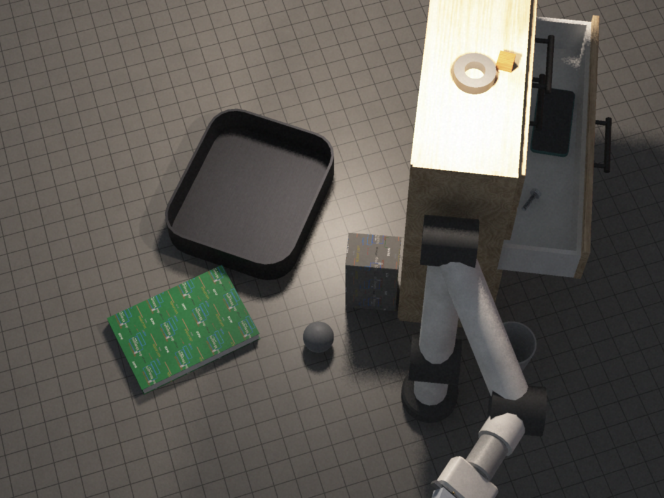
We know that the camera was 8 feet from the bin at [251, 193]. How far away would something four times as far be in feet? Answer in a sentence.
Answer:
That comes to 32 feet.
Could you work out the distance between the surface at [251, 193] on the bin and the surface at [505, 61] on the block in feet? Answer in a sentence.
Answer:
The distance from the surface at [251, 193] on the bin to the surface at [505, 61] on the block is 2 feet.
